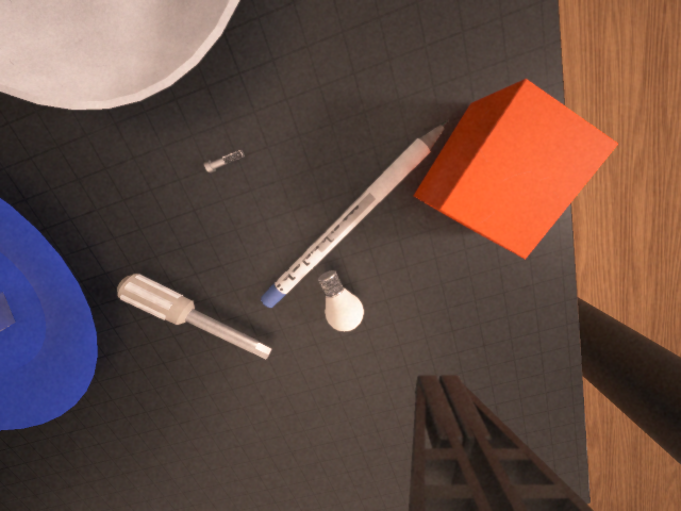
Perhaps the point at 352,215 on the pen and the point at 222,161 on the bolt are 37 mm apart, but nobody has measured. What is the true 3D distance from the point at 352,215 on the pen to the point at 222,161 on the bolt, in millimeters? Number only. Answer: 75
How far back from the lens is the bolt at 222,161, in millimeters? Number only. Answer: 149
